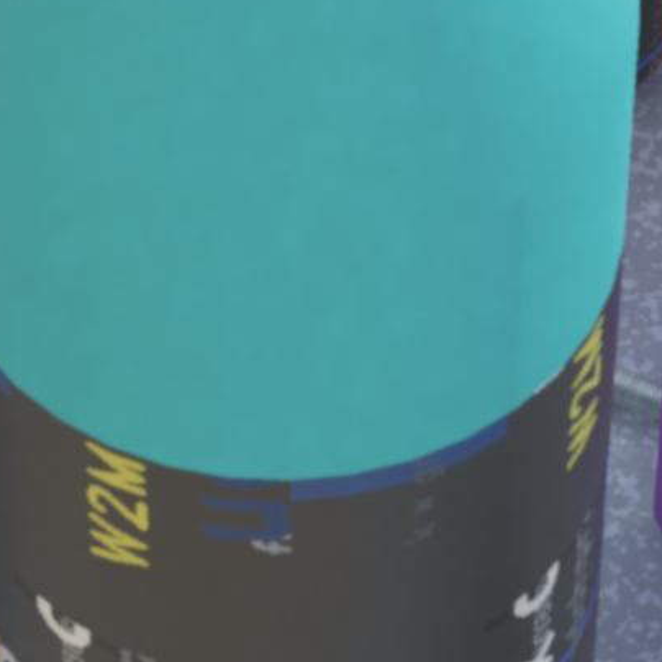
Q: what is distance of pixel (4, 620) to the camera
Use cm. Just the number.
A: 61.6
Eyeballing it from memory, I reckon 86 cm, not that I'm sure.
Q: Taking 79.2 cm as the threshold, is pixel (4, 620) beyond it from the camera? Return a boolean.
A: False
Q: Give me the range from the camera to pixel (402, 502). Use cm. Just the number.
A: 57.4
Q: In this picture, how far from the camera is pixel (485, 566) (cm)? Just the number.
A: 59.2
